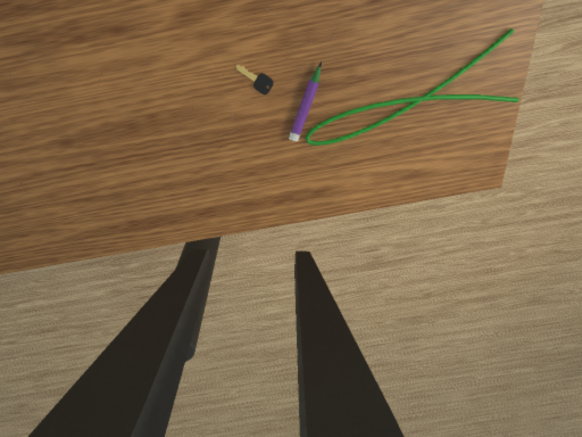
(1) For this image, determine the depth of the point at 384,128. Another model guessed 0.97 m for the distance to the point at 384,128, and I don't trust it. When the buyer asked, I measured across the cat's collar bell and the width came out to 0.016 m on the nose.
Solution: 0.401 m.
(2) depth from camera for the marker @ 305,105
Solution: 0.368 m.
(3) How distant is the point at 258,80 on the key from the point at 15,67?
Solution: 0.268 m.
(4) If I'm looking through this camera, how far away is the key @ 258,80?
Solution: 0.359 m.
